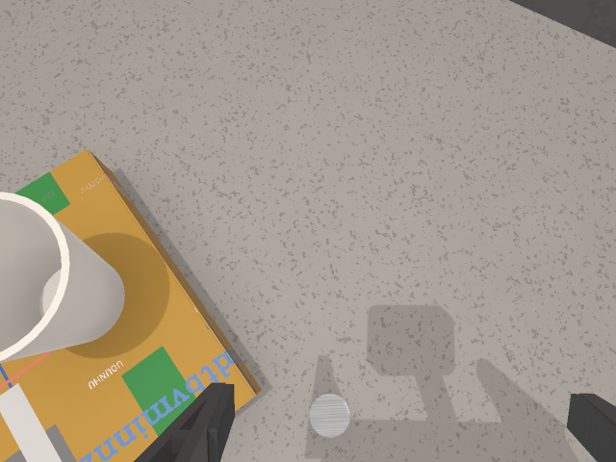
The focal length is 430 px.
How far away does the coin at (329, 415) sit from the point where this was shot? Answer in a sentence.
Seen from the camera, the coin at (329, 415) lies at a depth of 254 mm.
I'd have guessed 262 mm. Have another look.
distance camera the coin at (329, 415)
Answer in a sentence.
The depth at the coin at (329, 415) is 254 mm.
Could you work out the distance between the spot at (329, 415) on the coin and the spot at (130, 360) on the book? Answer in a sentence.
A string stretched from the spot at (329, 415) on the coin to the spot at (130, 360) on the book would measure 117 mm.
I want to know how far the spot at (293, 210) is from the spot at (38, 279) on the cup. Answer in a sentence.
Measured in 3D, the distance from the spot at (38, 279) on the cup to the spot at (293, 210) is 152 mm.
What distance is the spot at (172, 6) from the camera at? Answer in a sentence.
The spot at (172, 6) is at a depth of 333 mm.
